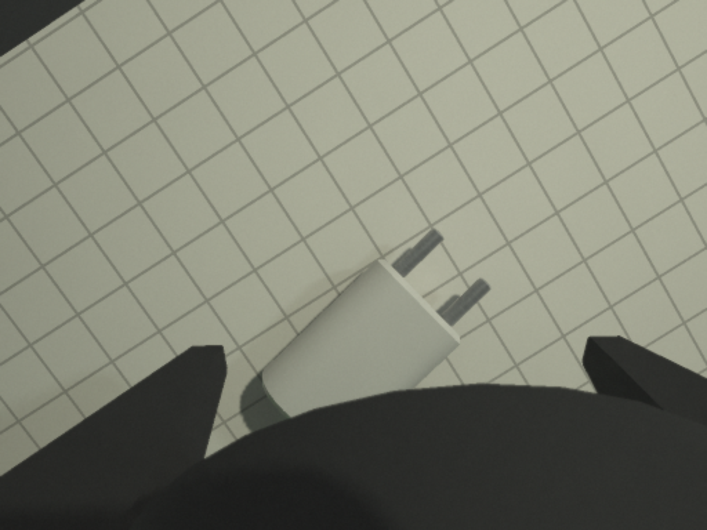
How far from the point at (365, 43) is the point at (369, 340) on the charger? ~8.1cm.
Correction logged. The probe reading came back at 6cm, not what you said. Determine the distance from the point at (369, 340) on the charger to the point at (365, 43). 6cm.
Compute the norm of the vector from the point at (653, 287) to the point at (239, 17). ~10.6cm.
